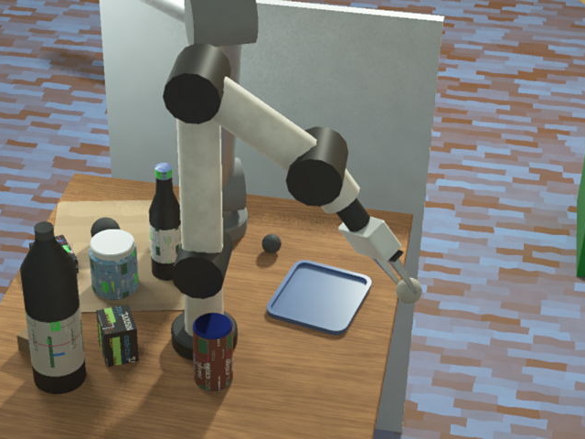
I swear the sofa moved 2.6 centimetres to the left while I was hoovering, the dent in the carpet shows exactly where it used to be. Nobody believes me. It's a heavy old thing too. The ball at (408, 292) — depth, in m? Approximately 2.12 meters.
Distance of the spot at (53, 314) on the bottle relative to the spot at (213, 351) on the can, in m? Approximately 0.26 meters.
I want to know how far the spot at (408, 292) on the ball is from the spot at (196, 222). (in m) Approximately 0.36 meters.
